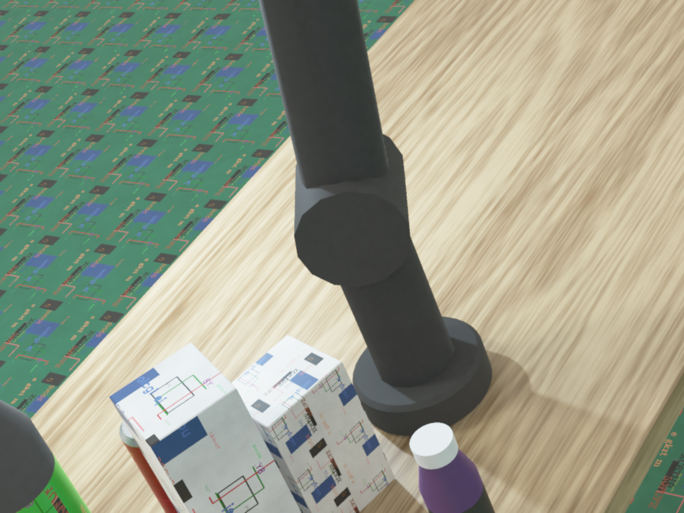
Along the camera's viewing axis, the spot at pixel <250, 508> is 1003 mm out.
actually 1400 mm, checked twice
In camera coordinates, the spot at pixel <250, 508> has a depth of 1400 mm.
